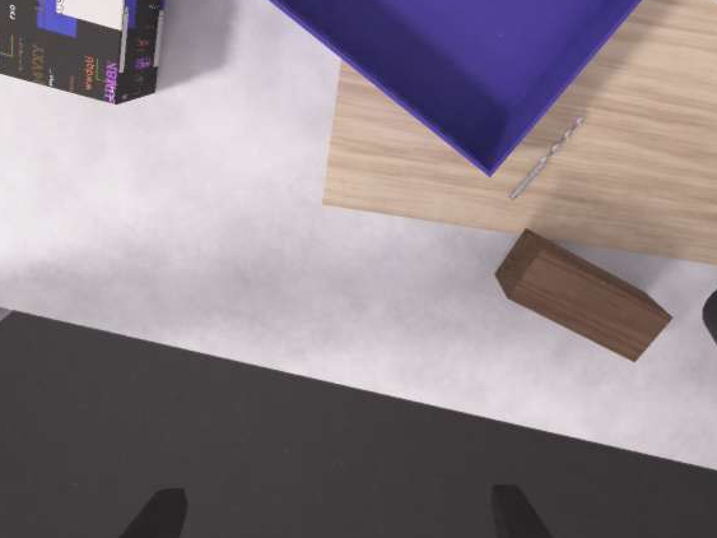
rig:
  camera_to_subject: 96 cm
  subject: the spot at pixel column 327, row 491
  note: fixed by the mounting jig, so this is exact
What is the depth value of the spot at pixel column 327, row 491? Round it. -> 96 cm.
